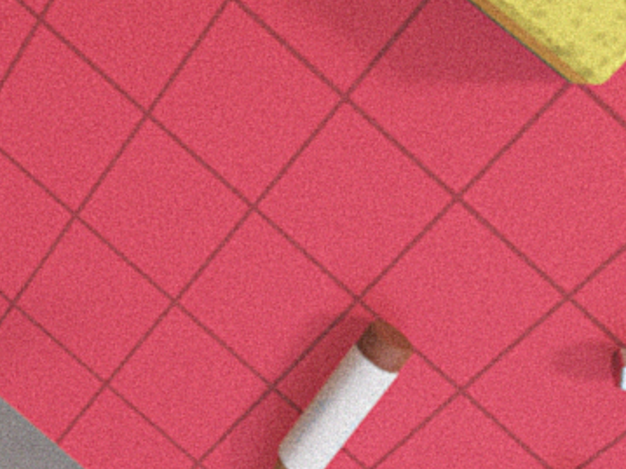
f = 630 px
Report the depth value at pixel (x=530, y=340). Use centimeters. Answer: It's about 21.3 cm away.
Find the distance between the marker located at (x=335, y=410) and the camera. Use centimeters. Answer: Looks like 21.3 cm.
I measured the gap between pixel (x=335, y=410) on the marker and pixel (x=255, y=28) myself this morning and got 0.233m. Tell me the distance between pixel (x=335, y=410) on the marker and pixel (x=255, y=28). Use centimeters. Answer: It comes to 23.3 cm.
